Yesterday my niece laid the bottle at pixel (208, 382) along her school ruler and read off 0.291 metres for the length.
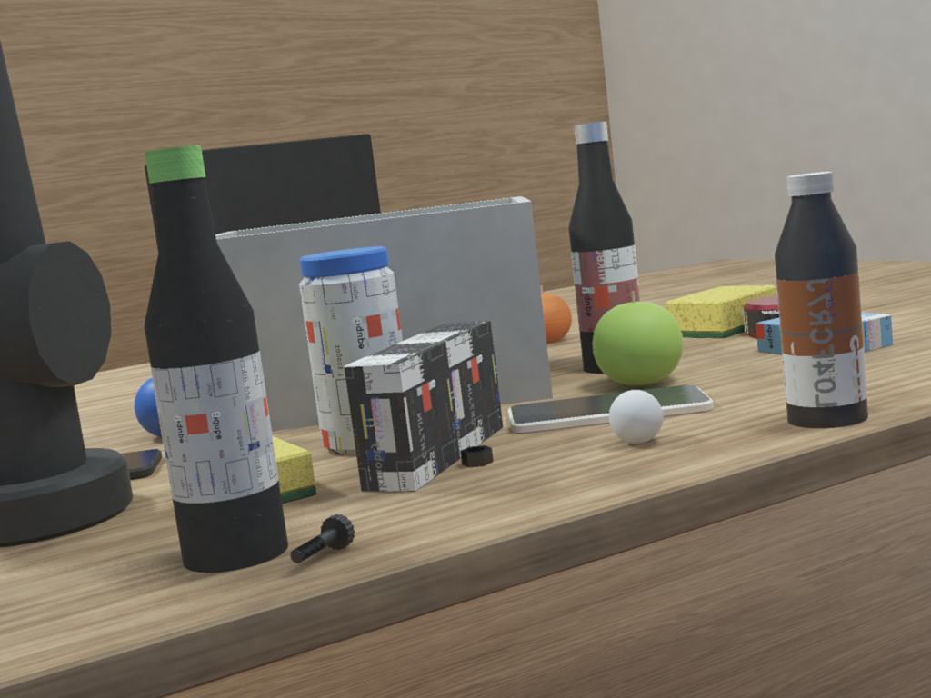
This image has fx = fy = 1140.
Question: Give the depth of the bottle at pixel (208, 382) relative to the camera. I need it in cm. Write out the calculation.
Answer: Actual size: about 29.1 cm, as given
Edge pixels: (171, 148), (238, 569)
Size in pixels = sqrt((238 - 171)^2 + (569 - 148)^2) = 426 px
Depth = focal length * actual size / size in pixels = 1140 * 29.1 / 426 = 77.9 cm
